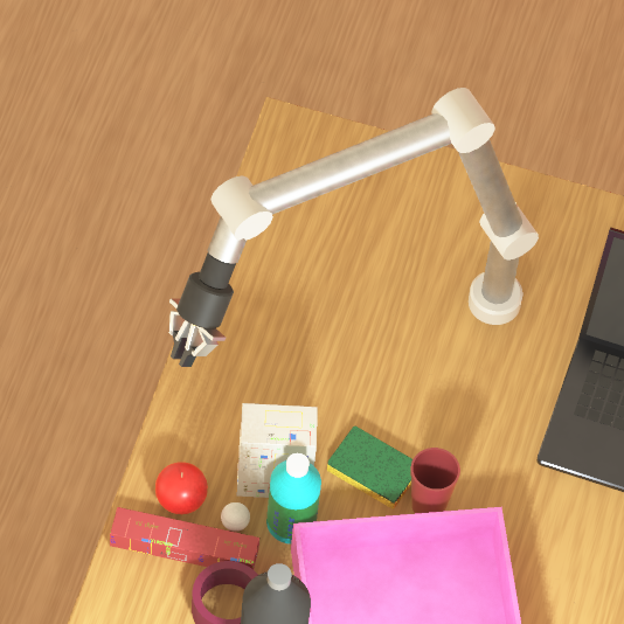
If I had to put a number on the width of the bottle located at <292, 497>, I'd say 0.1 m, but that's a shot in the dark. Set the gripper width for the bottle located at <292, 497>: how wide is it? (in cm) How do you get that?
Depth ≈ 446.1 cm
Endpoints: (269, 496), (318, 501)
Apparent size = √((318 - 269)² + (501 - 496)²) = 49 px
Focal length ≈ 3320 px
True size = depth × apparent size / focal length = 446.1 × 49 / 3320 = 6.6 cm
